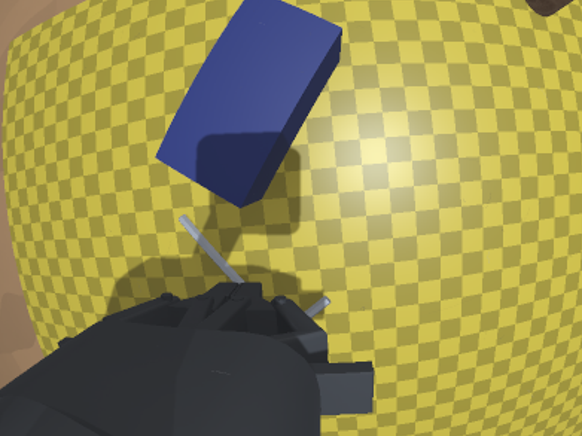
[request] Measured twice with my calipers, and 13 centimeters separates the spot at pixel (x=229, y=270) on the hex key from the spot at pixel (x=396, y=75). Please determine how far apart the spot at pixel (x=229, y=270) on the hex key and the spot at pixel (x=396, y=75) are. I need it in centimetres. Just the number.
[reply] 13
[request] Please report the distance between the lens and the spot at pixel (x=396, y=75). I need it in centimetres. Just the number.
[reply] 14.6
